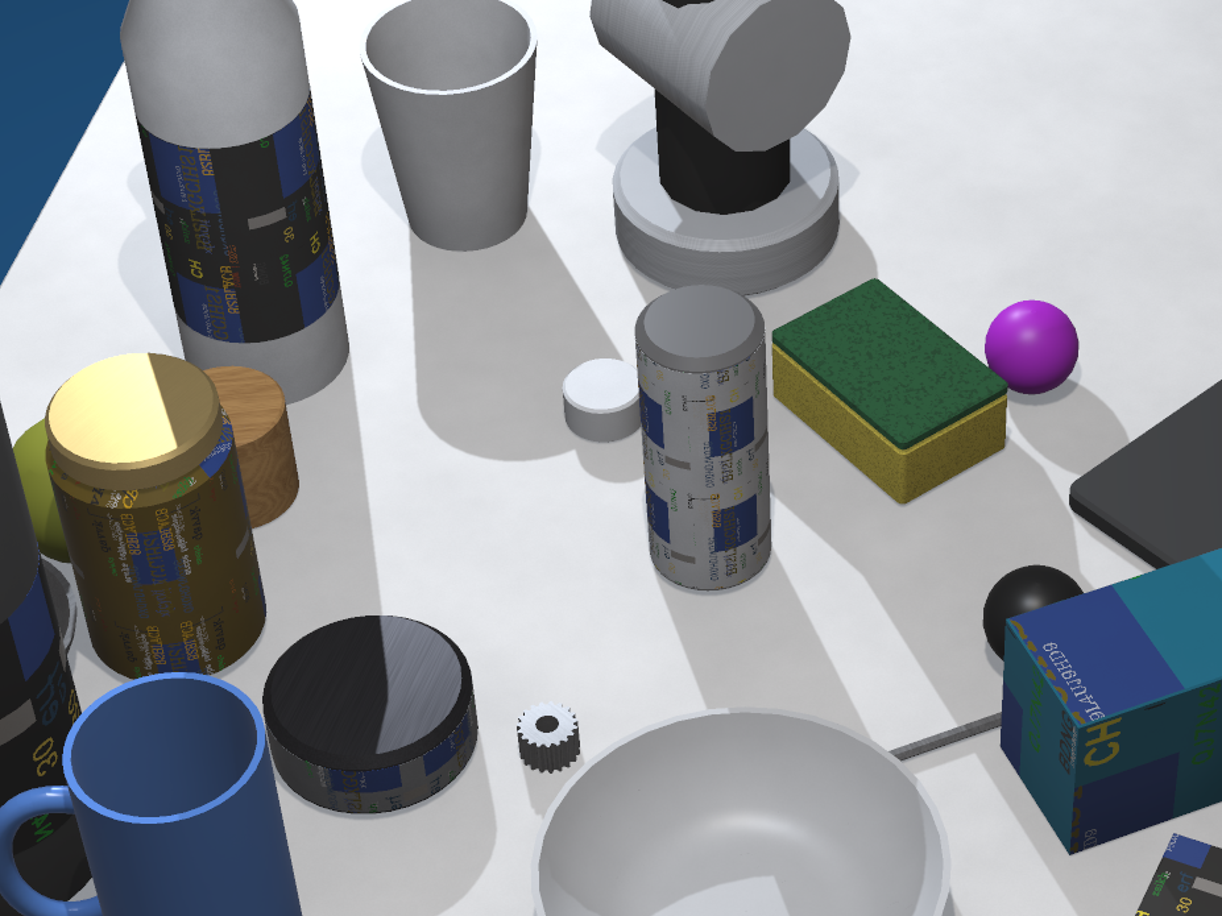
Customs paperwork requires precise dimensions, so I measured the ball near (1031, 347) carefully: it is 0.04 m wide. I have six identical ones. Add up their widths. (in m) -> 0.24 m
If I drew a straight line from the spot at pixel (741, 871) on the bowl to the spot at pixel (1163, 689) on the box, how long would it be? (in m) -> around 0.18 m
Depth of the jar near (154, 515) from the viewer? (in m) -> around 1.25 m
